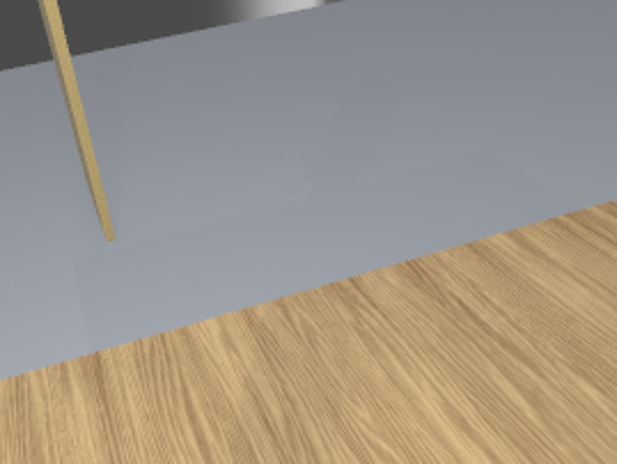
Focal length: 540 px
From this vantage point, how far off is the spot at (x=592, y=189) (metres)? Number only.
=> 2.459
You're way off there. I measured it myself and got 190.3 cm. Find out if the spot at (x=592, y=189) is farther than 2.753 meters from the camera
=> No.
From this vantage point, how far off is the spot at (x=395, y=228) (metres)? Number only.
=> 1.713
